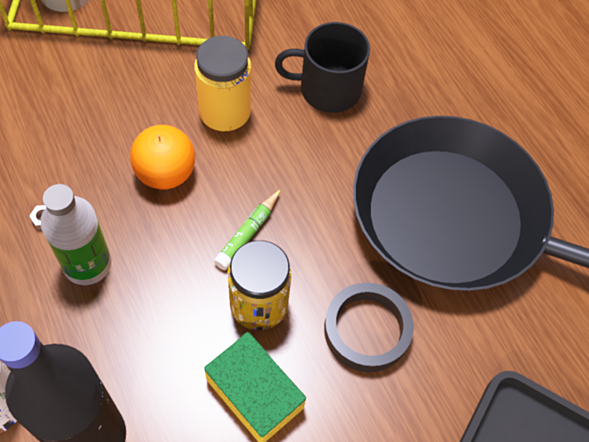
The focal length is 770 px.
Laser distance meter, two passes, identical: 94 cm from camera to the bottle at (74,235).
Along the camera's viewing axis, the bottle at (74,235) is 94 cm out.
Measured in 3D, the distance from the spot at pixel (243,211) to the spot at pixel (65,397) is 45.7 cm.
